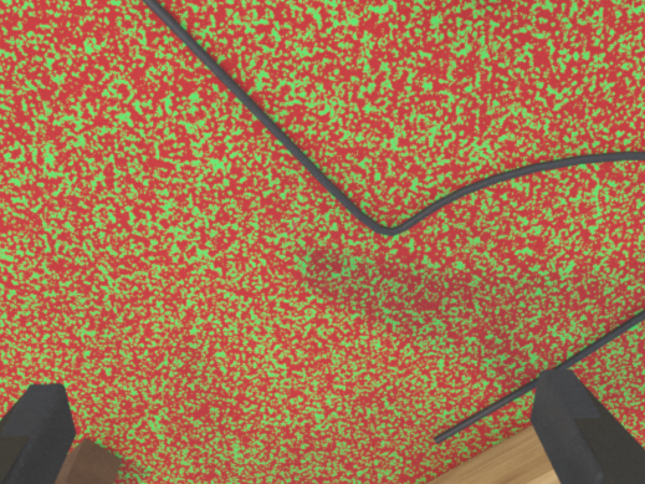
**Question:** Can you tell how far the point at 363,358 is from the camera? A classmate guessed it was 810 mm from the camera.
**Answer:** 239 mm.

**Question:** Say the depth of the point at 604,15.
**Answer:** 179 mm.

